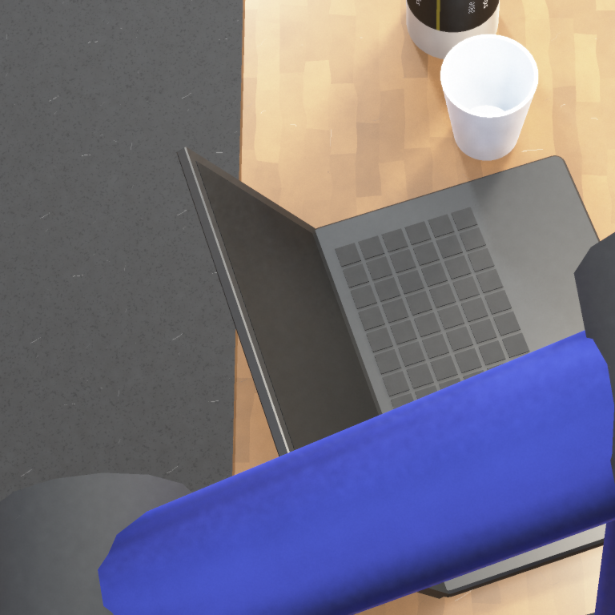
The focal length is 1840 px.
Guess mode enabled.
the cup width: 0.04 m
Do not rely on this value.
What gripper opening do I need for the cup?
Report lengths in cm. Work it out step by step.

Distance from the camera ≈ 140.4 cm
Endpoints: (441, 80), (527, 111)
Size in the image = √((527 - 441)² + (111 - 80)²) = 91 px
Actual size = distance from the camera · size in the image / focal length = 140.4 · 91 / 1840 = 6.9 cm
